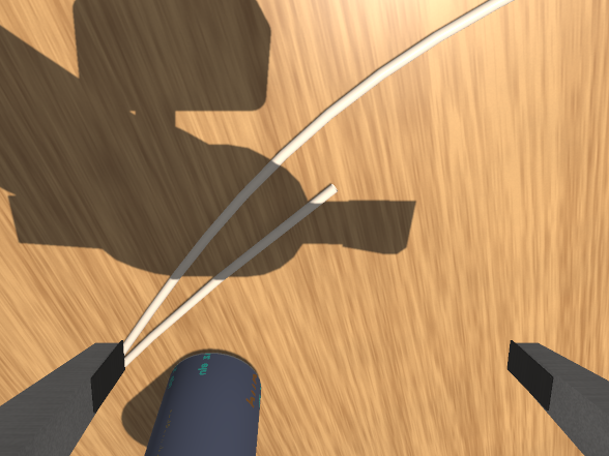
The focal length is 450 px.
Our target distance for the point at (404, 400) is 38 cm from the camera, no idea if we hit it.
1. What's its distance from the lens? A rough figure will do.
~27 cm.
